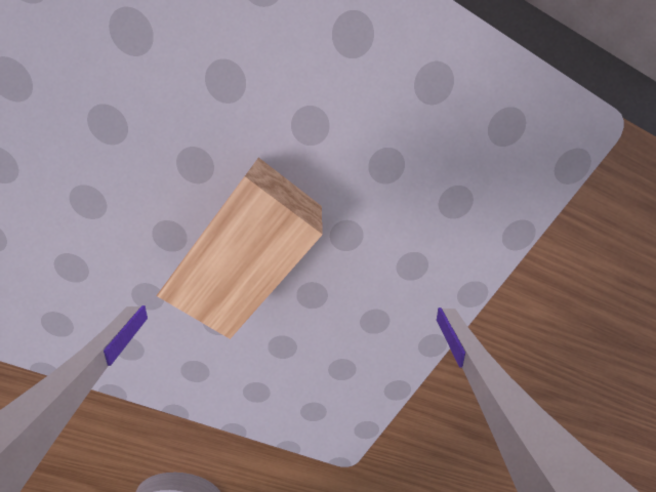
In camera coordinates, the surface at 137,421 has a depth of 33.3 cm.
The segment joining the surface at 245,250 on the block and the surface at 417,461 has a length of 30 cm.
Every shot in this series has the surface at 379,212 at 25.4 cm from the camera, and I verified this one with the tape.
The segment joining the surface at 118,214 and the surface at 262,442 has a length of 24.4 cm.
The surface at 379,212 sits 25.4 cm from the camera.
